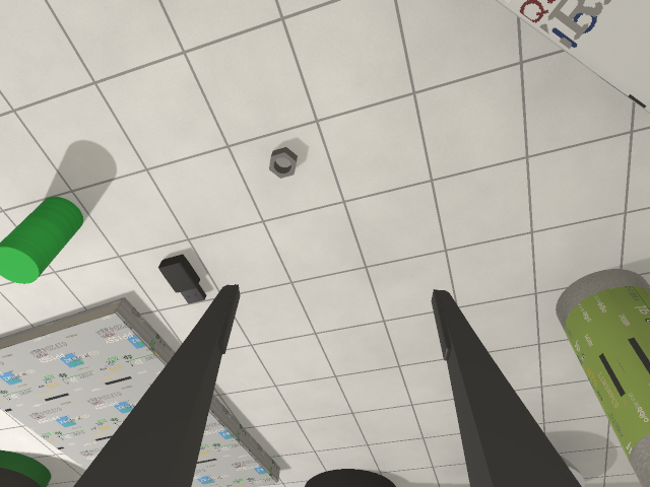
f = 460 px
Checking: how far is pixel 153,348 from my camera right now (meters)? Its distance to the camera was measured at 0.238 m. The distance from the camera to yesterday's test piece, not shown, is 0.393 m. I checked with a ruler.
You said it's 0.238 m.

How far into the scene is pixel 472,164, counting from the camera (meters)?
It's 0.178 m away.

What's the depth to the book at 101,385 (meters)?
That's 0.256 m.

